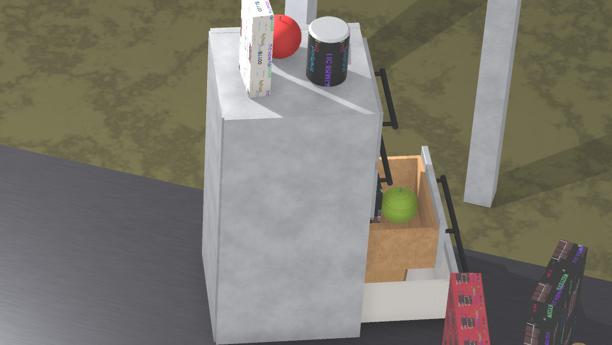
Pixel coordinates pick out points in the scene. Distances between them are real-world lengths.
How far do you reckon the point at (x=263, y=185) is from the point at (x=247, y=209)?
0.06 m
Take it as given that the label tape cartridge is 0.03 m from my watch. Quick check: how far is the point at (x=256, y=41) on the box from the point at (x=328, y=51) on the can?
0.14 m
